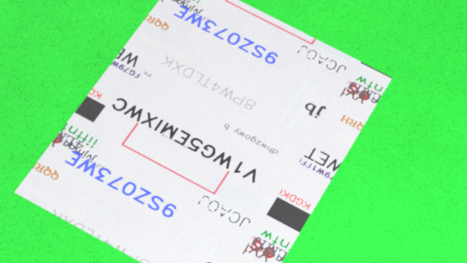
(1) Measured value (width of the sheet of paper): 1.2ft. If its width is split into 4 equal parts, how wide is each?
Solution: 0.3ft
